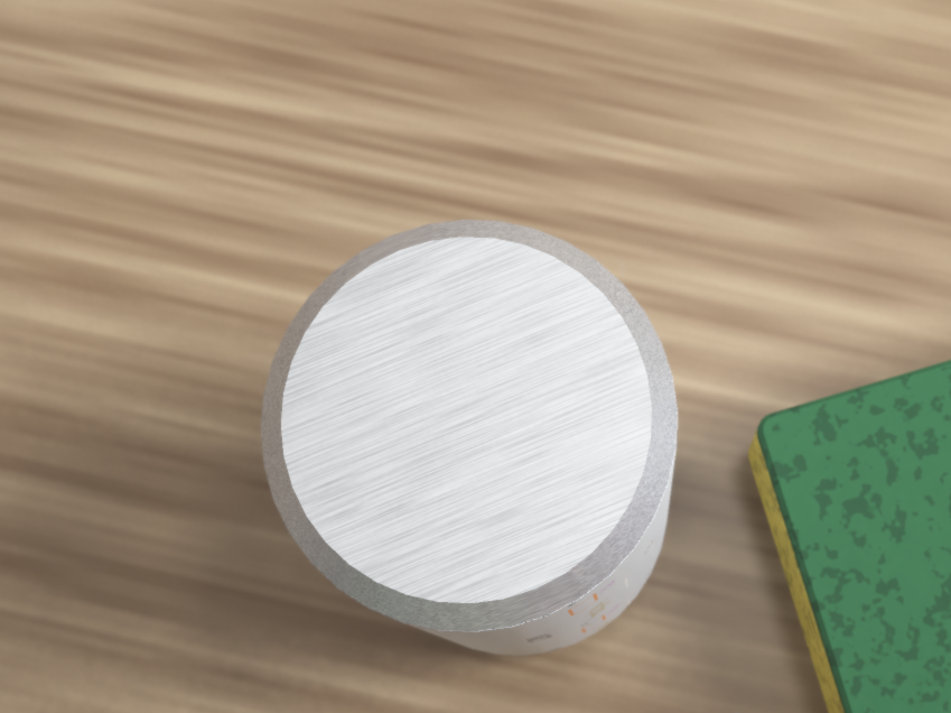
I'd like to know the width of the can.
~2.6 inches.
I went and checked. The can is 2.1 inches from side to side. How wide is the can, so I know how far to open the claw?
2.1 inches.
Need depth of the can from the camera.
~8.7 inches.
